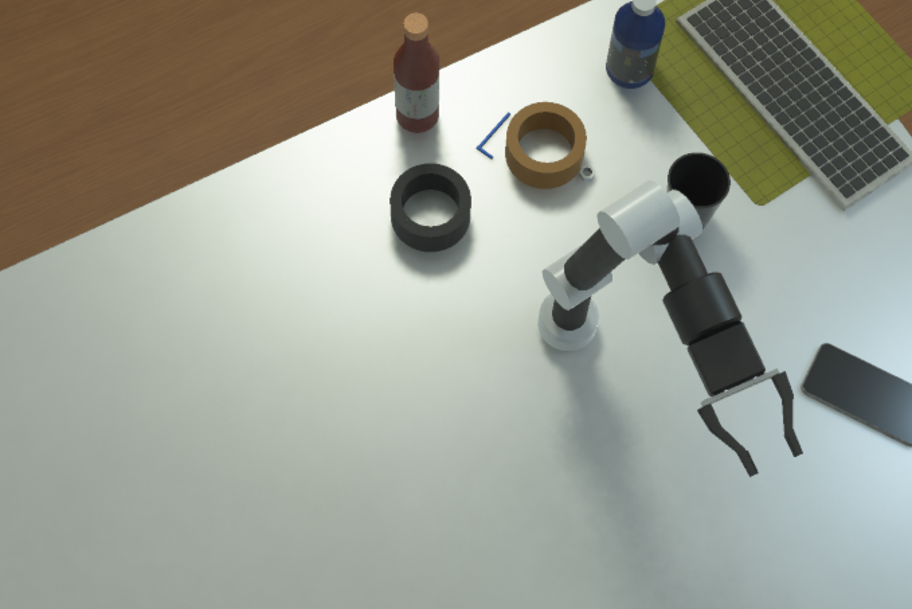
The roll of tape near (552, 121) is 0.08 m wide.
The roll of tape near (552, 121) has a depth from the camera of 1.66 m.
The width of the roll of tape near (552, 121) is 0.08 m.
